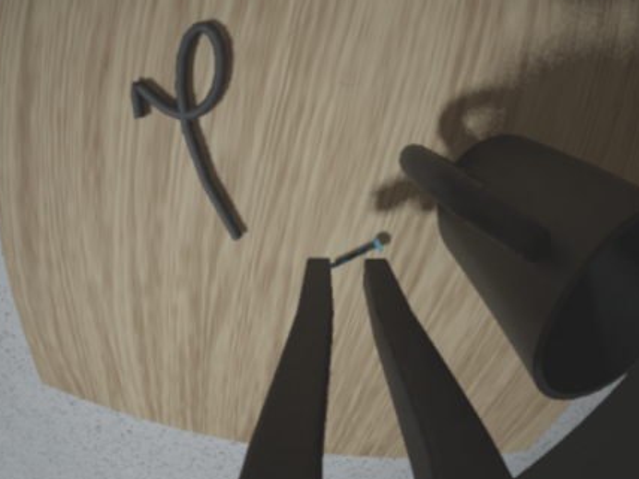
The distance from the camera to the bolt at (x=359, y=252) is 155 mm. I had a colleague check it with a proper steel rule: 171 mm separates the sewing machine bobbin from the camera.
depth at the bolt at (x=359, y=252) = 155 mm
